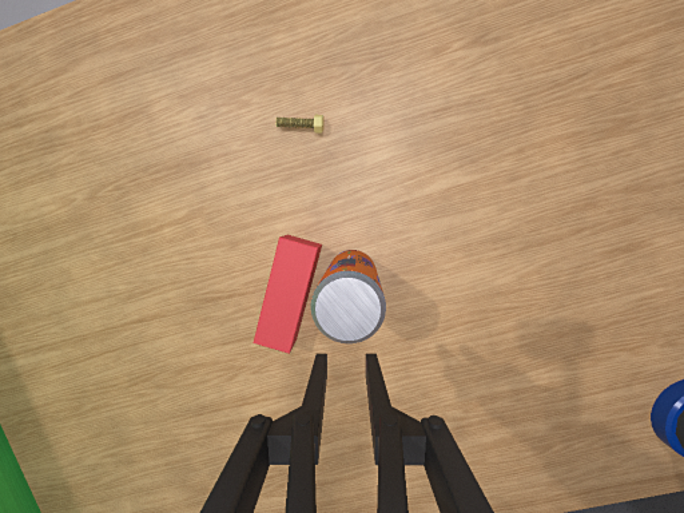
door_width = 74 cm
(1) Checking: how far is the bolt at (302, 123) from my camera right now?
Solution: 31.2 cm.
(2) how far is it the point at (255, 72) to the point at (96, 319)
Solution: 34.3 cm.
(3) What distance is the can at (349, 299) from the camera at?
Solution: 20.8 cm.
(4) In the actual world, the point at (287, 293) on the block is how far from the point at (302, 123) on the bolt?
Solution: 17.4 cm.
